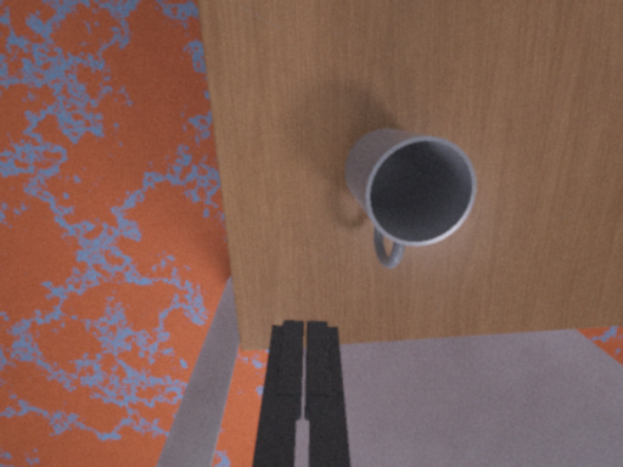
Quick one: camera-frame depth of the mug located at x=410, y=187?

36.9 centimeters

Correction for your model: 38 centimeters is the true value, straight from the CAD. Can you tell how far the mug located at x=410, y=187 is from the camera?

38 centimeters

